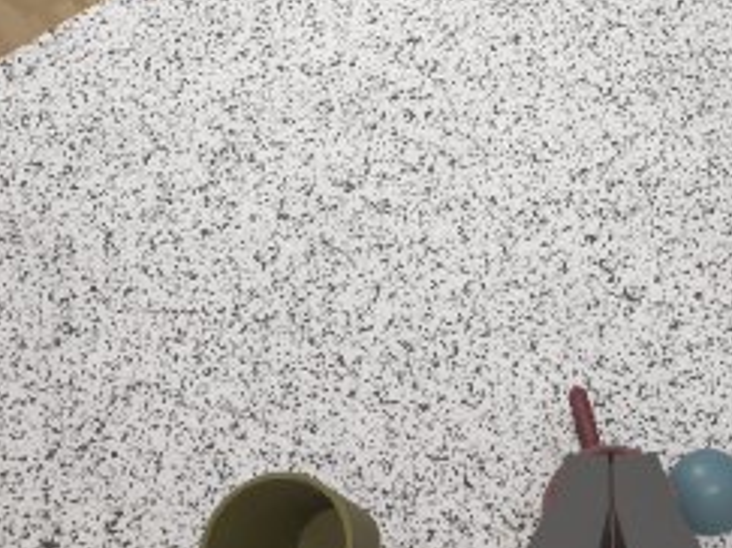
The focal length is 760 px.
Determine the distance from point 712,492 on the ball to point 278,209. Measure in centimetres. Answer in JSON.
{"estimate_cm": 32}
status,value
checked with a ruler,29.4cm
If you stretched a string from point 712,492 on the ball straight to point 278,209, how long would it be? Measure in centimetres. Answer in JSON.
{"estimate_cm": 29.4}
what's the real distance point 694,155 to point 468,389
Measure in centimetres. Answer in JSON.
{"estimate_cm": 19.3}
